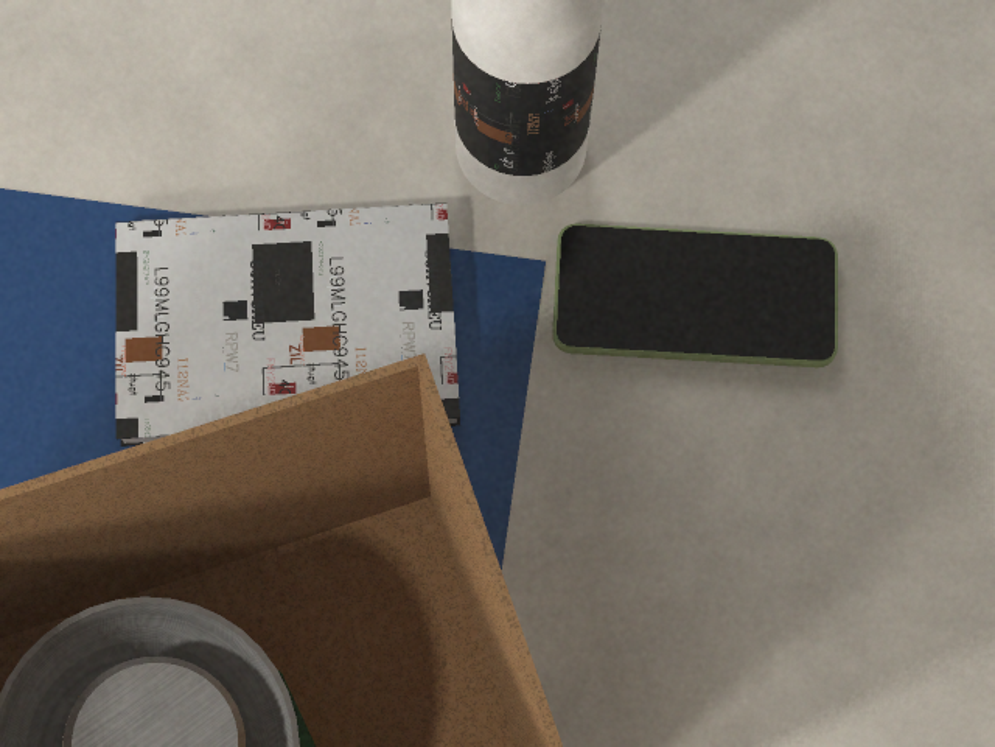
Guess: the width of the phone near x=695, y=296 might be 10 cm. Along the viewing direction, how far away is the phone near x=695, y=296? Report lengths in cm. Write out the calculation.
True span ≈ 7.7 cm
Opposite edges: (693, 360), (700, 231)
Span in the image = √((700 − 693)² + (360 − 231)²) = 129 px
Focal length ≈ 1930 px
Depth = focal length × true span ÷ span in the image = 1930 × 7.7 ÷ 129 = 115.2 cm
